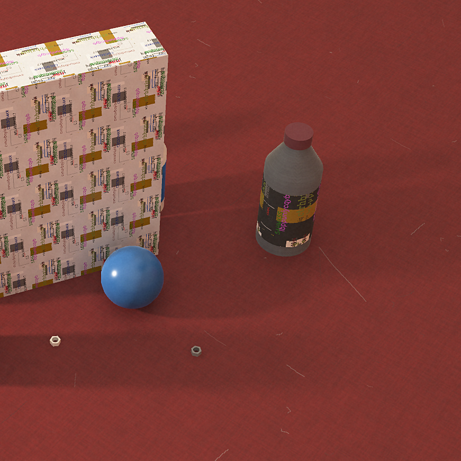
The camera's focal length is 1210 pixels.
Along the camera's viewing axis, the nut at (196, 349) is 1.25 meters out.
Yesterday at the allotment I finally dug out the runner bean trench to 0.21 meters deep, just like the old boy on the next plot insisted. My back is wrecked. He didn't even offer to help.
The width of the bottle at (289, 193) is 0.06 meters.
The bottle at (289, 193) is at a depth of 1.29 meters.
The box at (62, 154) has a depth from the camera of 1.19 meters.
